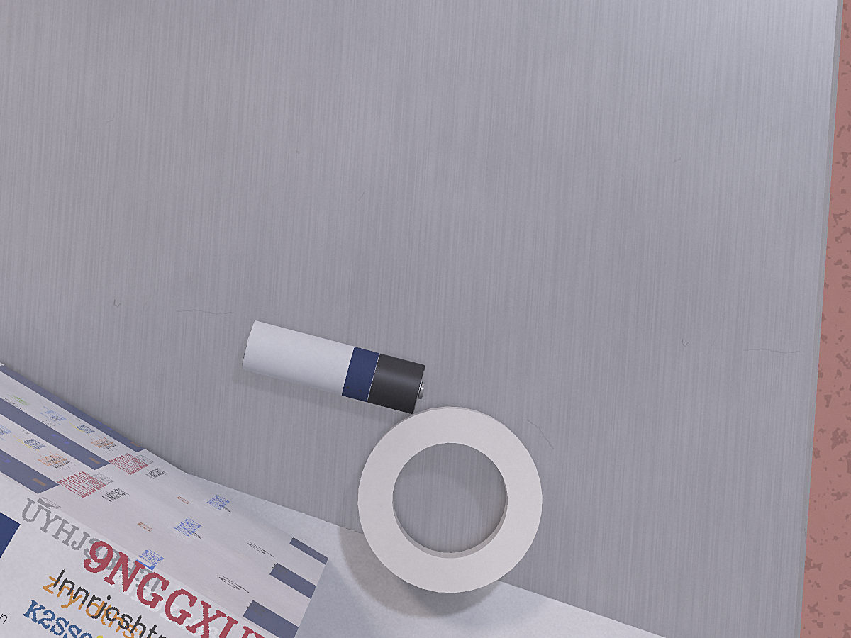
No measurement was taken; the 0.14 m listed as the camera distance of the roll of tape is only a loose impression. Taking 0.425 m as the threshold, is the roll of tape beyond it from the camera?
Yes.
